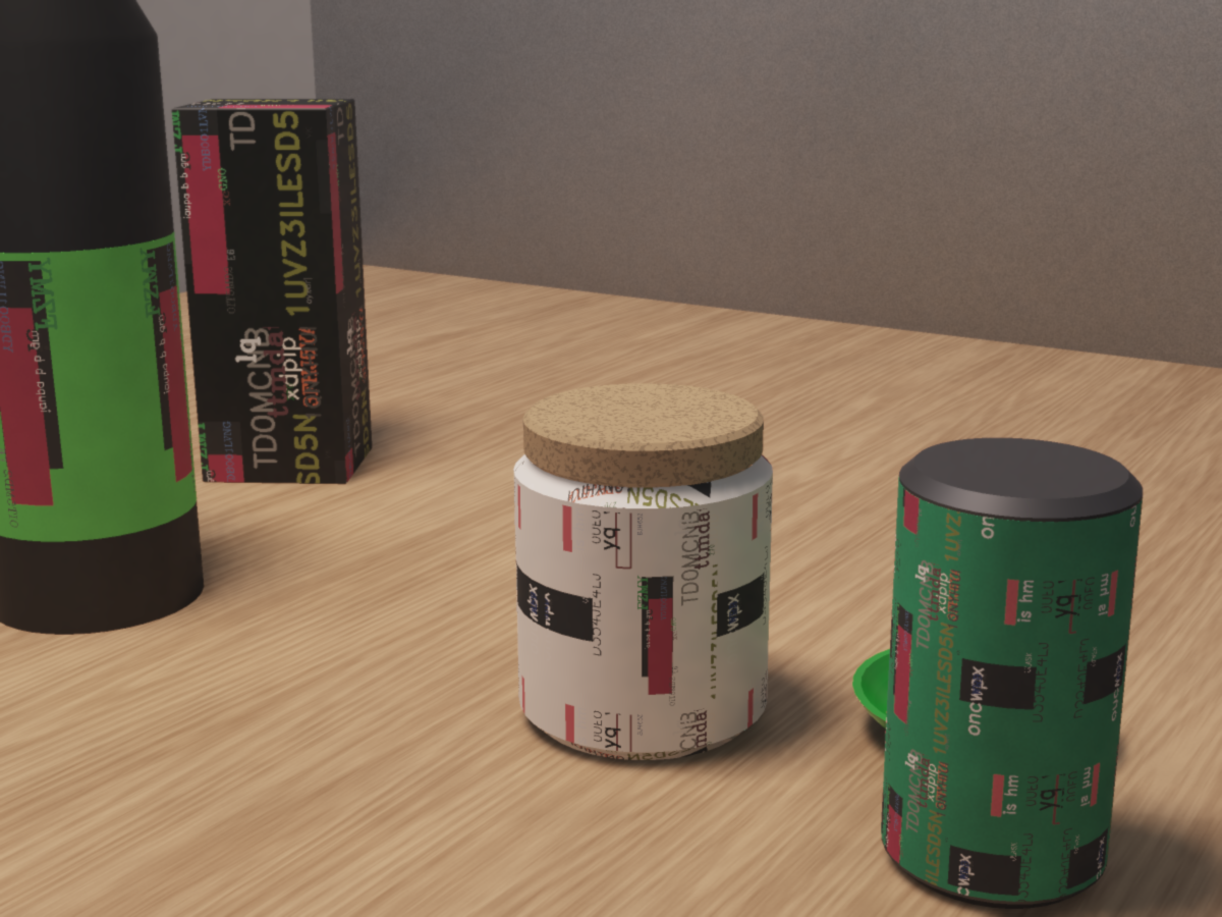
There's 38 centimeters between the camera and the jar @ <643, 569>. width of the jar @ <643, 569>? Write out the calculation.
Depth ≈ 38.0 cm, as given
Edges: (516, 571), (770, 571)
Size in pixels = 770 − 516 = 254 px
Focal length ≈ 1580 px
Real size = depth × size in pixels ÷ focal length = 38.0 × 254 ÷ 1580 = 6.1 cm
